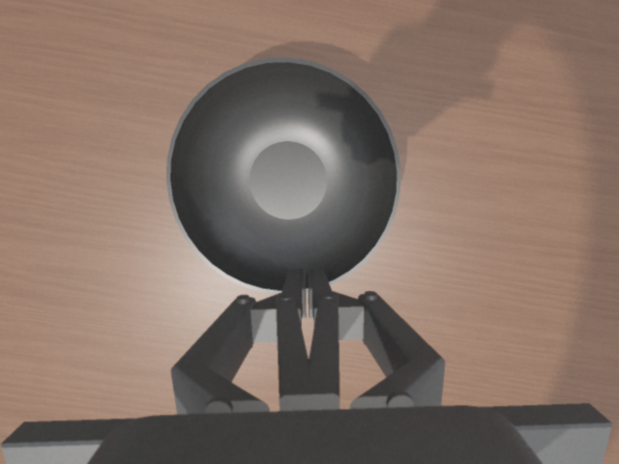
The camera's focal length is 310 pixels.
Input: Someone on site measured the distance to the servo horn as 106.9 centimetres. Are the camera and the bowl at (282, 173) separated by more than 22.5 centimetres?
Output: yes
